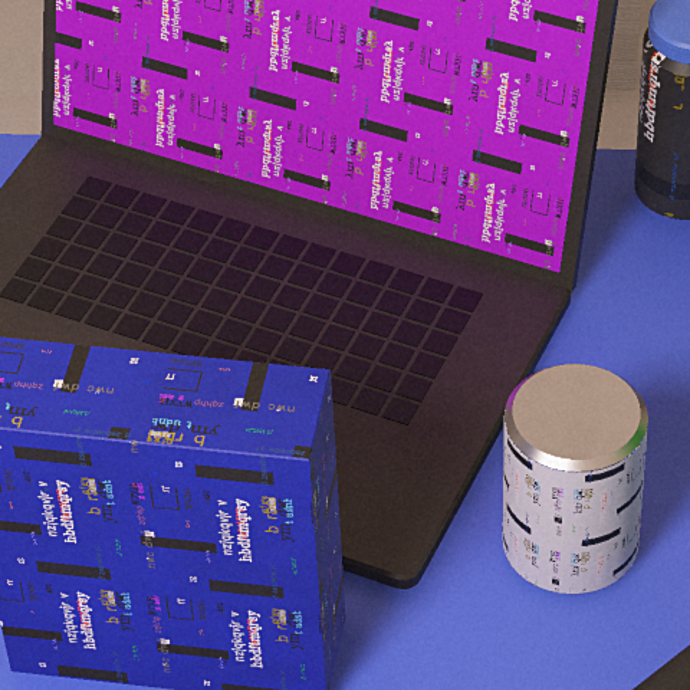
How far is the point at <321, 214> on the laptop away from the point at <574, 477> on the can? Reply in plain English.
Approximately 0.33 m.
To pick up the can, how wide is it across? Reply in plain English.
Something like 0.07 m.
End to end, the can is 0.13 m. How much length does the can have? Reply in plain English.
The answer is 0.13 m.
